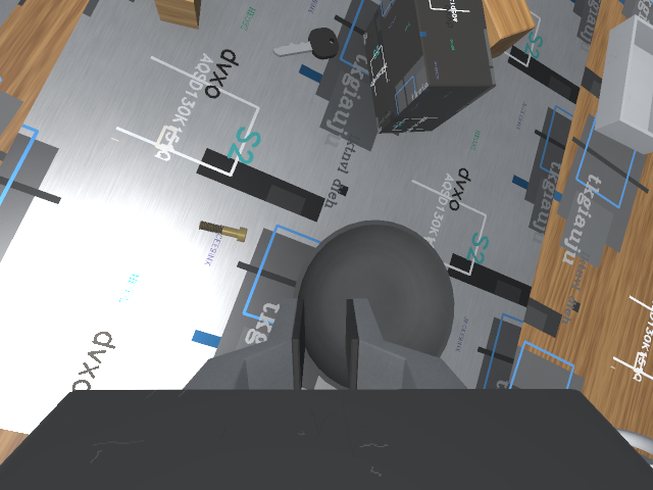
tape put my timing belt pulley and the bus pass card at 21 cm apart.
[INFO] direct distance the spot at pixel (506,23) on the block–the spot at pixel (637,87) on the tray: 20 cm
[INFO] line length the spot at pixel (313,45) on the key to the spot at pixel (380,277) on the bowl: 17 cm
